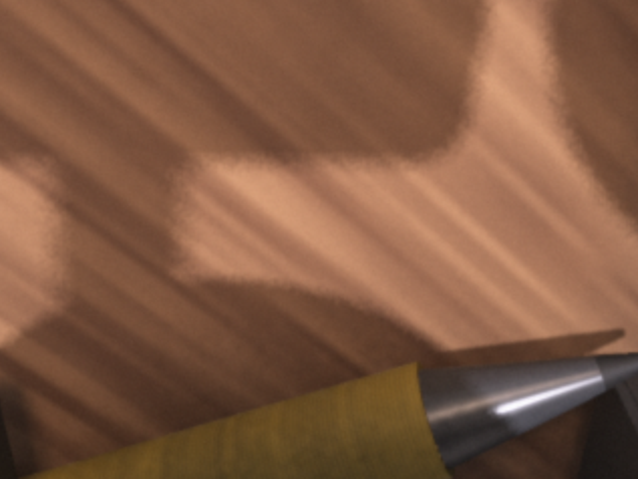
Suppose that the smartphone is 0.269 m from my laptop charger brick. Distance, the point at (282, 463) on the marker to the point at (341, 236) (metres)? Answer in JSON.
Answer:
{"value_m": 0.029}
